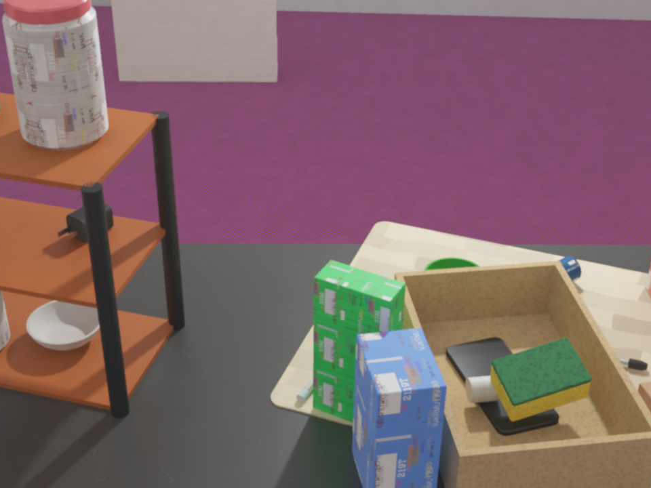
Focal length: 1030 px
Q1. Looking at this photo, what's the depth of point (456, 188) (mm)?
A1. 3179 mm

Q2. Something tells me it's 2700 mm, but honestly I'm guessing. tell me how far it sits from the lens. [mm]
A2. 3179 mm

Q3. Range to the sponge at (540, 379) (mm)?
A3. 1050 mm

